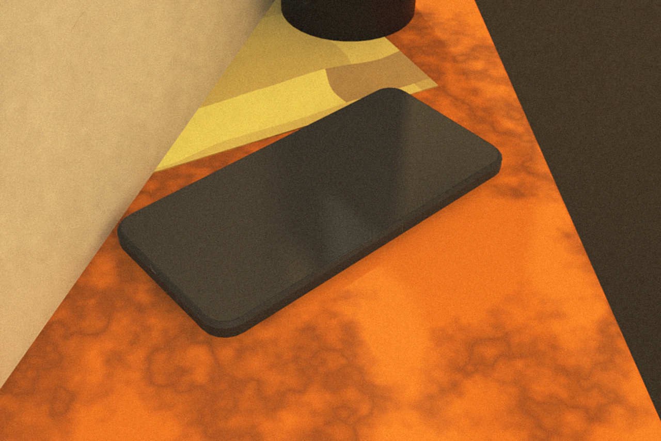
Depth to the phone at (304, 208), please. 36 centimeters
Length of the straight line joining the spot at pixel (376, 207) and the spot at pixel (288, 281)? 5 centimeters
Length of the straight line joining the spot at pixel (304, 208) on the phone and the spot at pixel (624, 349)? 13 centimeters
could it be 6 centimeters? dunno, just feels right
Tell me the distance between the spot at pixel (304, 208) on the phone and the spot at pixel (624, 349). 13 centimeters
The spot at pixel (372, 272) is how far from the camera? 34 centimeters
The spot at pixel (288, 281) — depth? 33 centimeters
